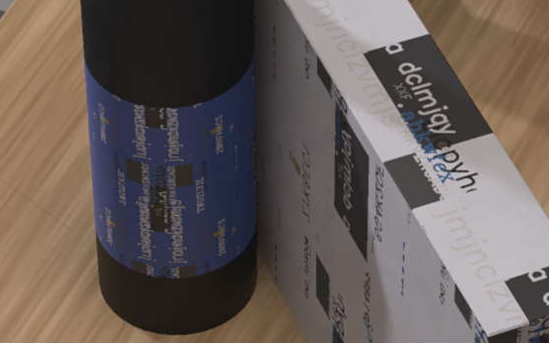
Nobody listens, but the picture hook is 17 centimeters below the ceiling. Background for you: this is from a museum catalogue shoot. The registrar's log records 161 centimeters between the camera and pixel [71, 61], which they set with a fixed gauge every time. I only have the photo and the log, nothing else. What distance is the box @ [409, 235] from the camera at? approx. 128 centimeters
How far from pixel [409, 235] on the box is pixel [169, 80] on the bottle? approx. 14 centimeters
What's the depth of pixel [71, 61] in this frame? 161 centimeters
